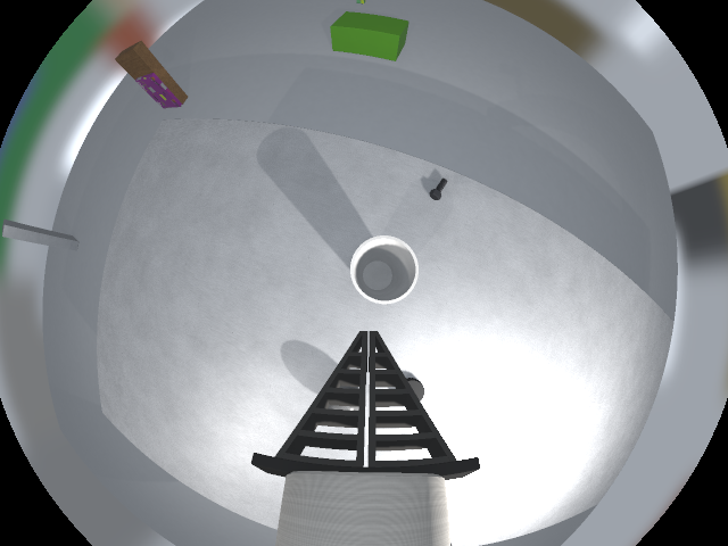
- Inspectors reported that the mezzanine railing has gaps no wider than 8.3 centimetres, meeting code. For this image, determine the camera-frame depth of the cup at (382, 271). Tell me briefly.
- 32 centimetres, roughly.
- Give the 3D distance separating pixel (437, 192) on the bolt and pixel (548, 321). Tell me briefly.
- Roughly 29 centimetres in a straight line.
